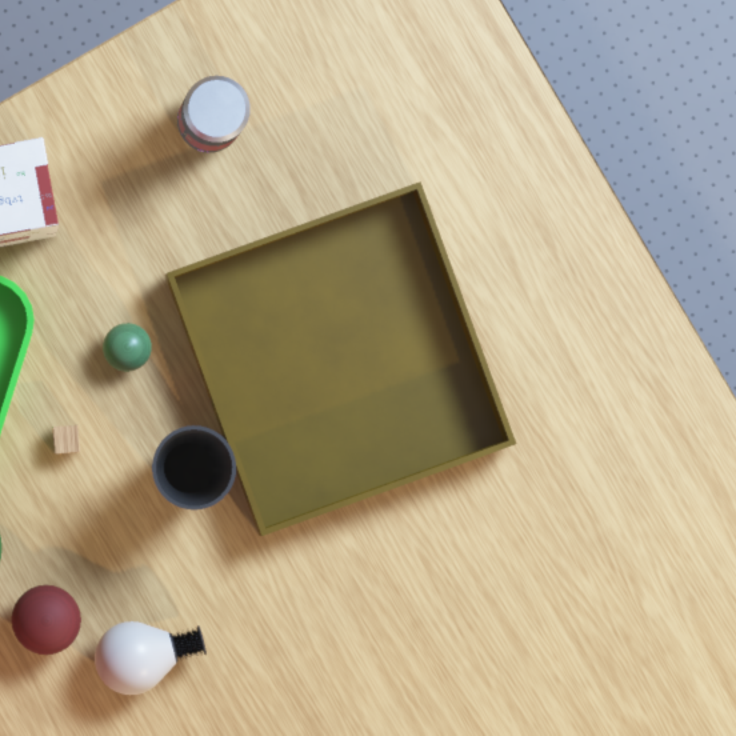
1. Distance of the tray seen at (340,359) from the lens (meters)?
~3.91 meters.
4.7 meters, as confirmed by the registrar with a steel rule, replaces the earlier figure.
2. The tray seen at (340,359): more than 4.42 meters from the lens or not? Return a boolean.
True
